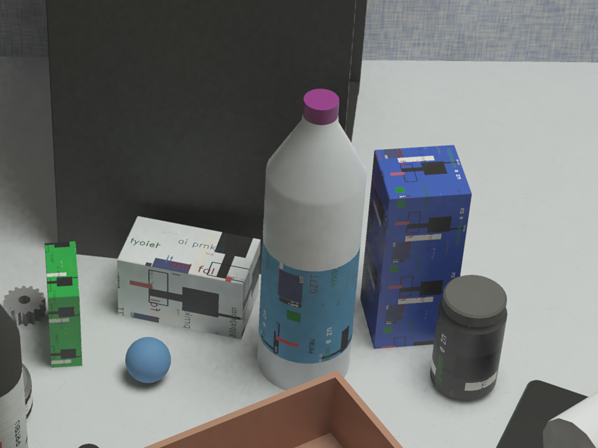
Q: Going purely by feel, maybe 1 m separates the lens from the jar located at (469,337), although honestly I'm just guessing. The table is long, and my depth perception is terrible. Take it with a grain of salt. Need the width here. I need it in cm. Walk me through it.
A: Distance ≈ 165.9 cm
Opposite edges: (435, 332), (502, 342)
Span in pixels = √((502 − 435)² + (342 − 332)²) = 68 px
Focal length ≈ 1820 px
True span = distance × span in pixels ÷ focal length = 165.9 × 68 ÷ 1820 = 6.2 cm
